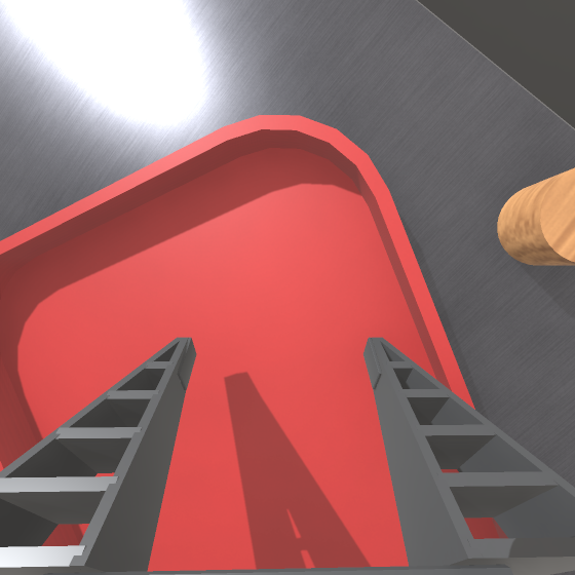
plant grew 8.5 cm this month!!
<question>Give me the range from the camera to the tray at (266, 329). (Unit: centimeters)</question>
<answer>About 11.2 cm.</answer>
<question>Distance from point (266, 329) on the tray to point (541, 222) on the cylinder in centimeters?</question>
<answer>About 9.4 cm.</answer>
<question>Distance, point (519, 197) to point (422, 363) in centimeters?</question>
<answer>About 6.5 cm.</answer>
